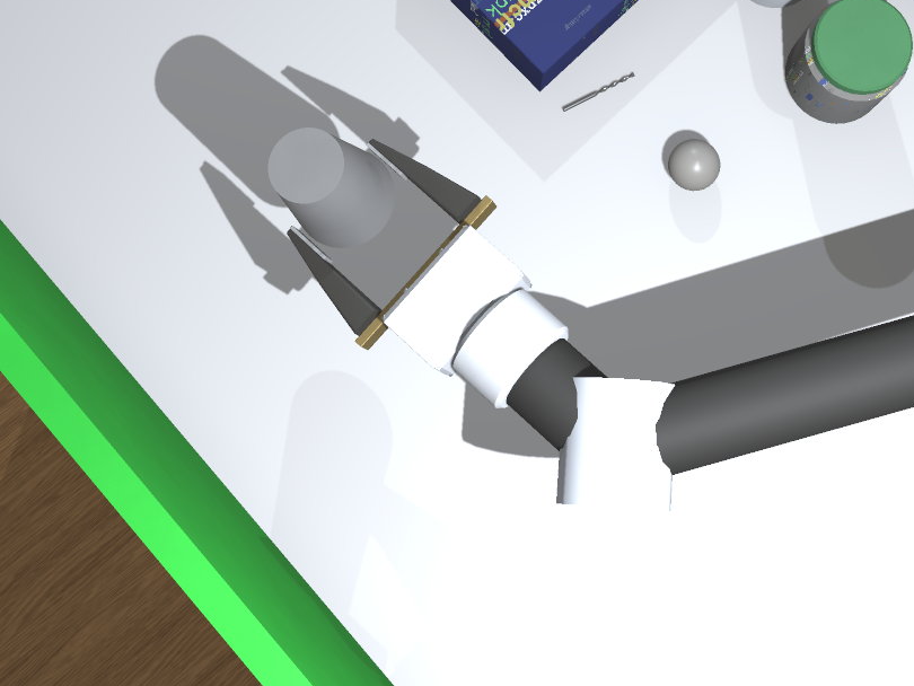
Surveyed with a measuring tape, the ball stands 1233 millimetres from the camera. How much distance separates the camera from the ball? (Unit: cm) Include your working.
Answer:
Distance from the camera = 123.3 cm (given)
So the depth is 123.3 cm.
